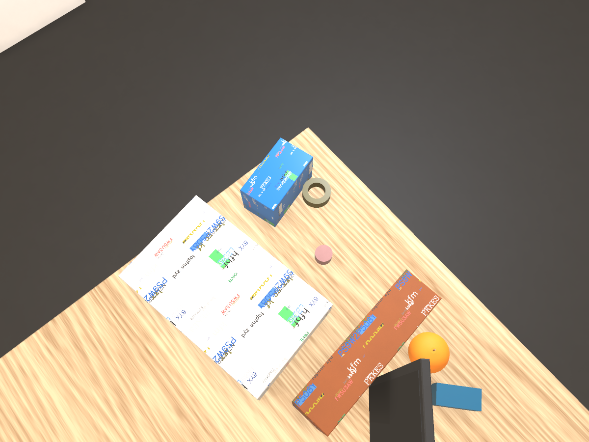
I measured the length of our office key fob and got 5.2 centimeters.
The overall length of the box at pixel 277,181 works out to 13.9 centimeters.
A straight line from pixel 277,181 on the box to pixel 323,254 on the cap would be 15 centimeters long.
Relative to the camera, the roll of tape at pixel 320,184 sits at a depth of 94.3 centimeters.
